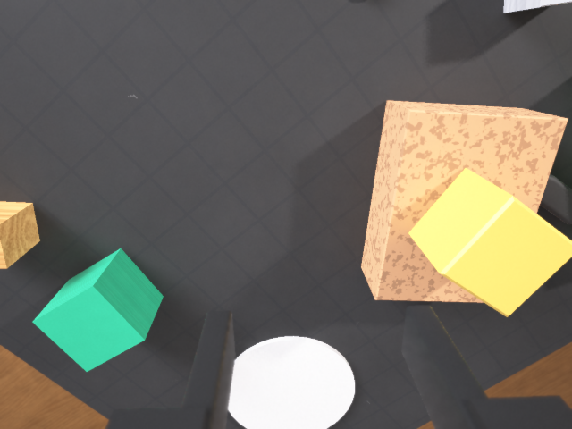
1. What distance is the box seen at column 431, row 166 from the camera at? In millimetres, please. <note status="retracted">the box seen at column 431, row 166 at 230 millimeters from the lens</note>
Around 191 millimeters
